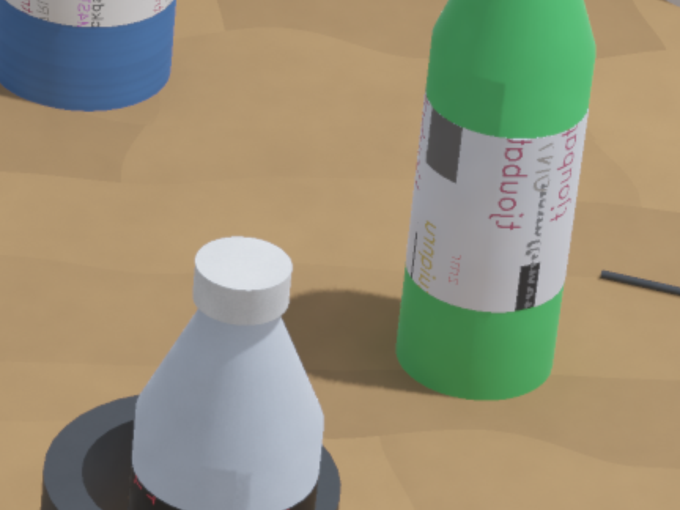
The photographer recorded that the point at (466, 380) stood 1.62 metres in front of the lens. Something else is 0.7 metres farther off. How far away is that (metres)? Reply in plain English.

It works out to 2.32 metres.

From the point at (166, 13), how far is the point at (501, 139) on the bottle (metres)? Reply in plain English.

Straight line: 0.25 metres.

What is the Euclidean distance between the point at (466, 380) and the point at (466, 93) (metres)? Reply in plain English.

I get 0.12 metres.

